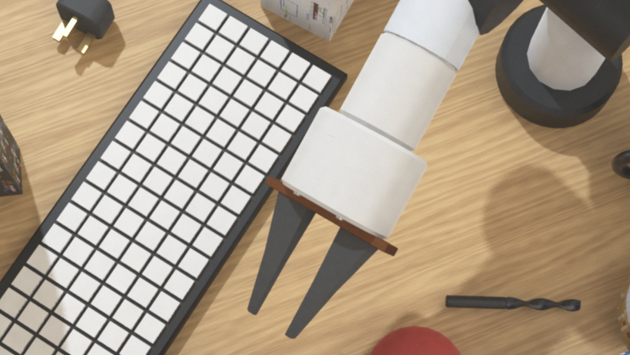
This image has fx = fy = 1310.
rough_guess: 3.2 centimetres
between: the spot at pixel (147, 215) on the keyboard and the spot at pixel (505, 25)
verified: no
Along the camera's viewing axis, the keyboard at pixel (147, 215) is 97.2 centimetres out.
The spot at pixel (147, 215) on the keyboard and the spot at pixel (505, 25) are 32 centimetres apart.
